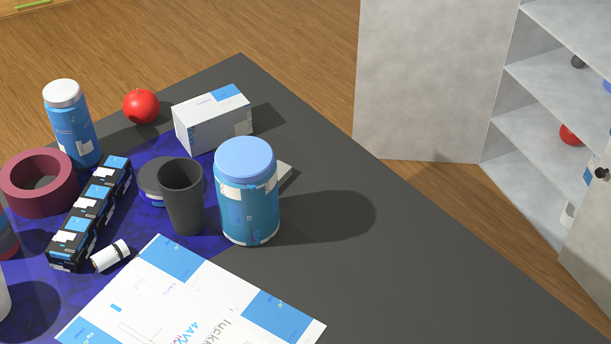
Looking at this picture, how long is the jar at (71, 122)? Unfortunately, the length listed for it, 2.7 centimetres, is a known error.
The true length of the jar at (71, 122), not its pixel size, is 15.2 centimetres.
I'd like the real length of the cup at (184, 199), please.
The longest visible dimension of the cup at (184, 199) is 11.9 centimetres.
